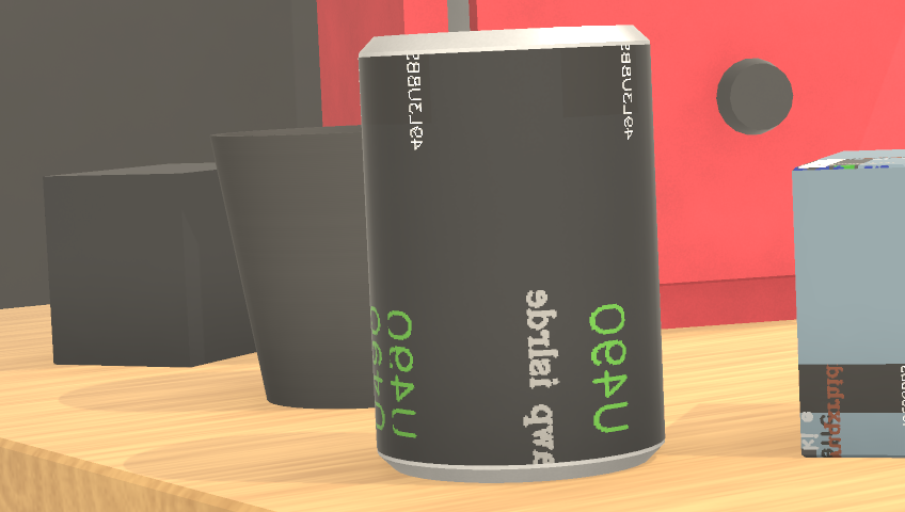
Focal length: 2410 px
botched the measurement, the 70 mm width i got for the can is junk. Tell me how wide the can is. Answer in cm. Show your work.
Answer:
Distance: about 60.3 cm
Edge pixels: (368, 261), (657, 249)
Size in pixels = sqrt((657 - 368)^2 + (261 - 249)^2) = 289 px
True size = distance * size in pixels / focal length = 60.3 * 289 / 2410 = 7.2 cm
